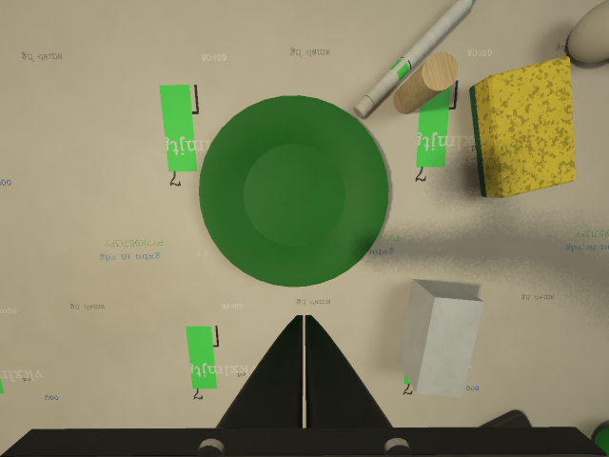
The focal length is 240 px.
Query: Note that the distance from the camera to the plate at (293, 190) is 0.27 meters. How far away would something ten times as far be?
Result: That would be 2.7 meters.
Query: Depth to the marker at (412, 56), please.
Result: Depth: 0.238 meters.
